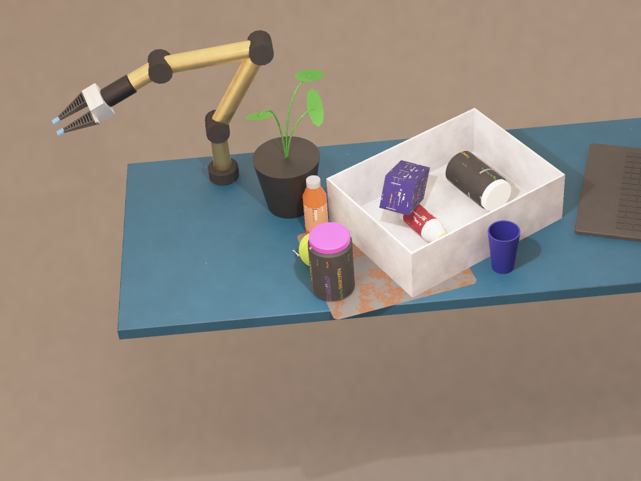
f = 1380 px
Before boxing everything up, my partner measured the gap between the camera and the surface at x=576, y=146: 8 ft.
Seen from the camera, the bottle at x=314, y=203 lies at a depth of 7 ft.
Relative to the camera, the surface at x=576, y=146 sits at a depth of 8 ft.
